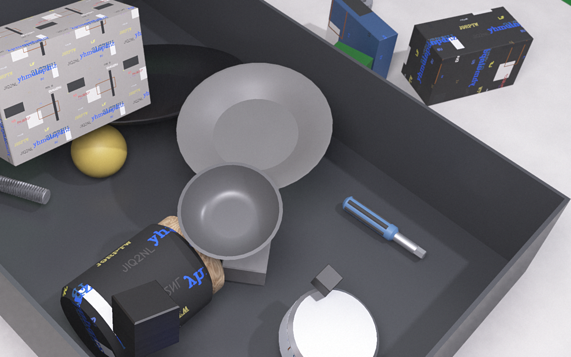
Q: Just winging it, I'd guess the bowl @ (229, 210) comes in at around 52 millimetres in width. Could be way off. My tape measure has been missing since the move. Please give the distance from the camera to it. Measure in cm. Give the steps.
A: Actual size ~ 9.0 cm
Edge pixels: (177, 211), (282, 211)
Size in the image = 282 - 177 = 105 px
Focal length ~ 730 px
Distance from the camera = focal length * actual size / size in the image = 730 * 9.0 / 105 = 62.6 cm
